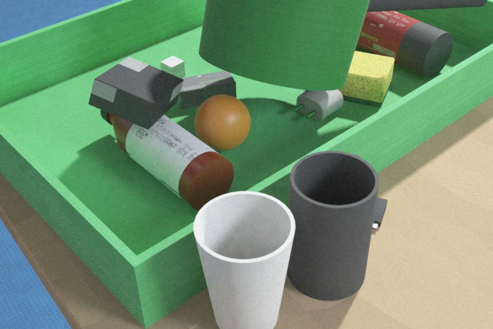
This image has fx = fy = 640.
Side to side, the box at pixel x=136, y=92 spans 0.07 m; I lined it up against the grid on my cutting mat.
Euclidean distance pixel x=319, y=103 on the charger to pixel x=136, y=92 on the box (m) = 0.18
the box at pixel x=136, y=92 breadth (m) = 0.07
